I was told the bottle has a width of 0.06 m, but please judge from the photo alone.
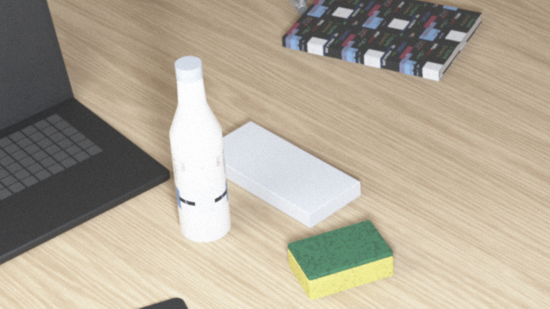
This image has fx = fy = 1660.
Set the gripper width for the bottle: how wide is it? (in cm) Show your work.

Depth ≈ 189.7 cm
Endpoints: (171, 152), (223, 146)
Size in pixels = √((223 - 171)² + (152 - 146)²) = 52 px
Physical size = depth · size in pixels / focal length = 189.7 · 52 / 1660 = 5.9 cm
